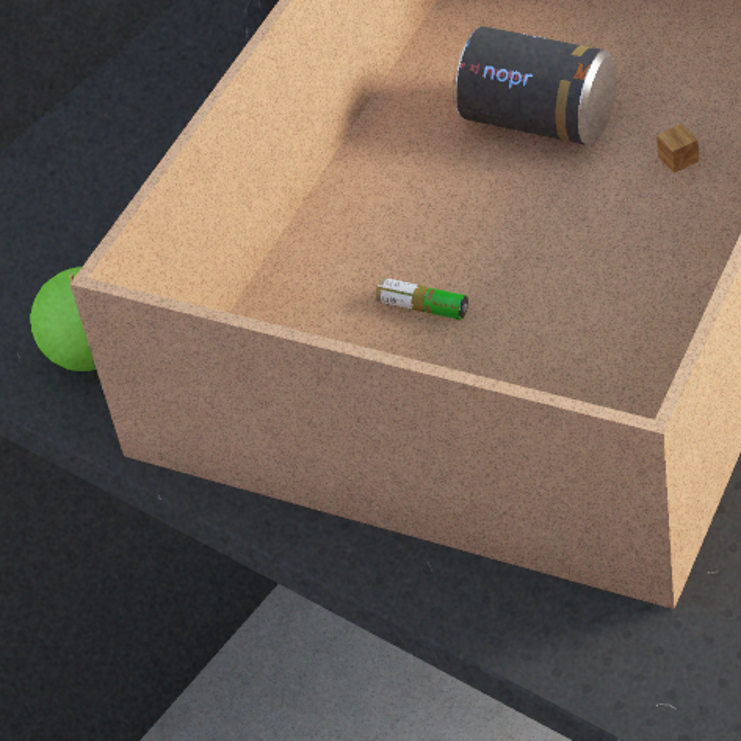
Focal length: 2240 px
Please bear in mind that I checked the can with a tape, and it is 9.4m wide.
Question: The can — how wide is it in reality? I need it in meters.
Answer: That 9.4m doesn't fit this picture. I'd estimate 0.07m.

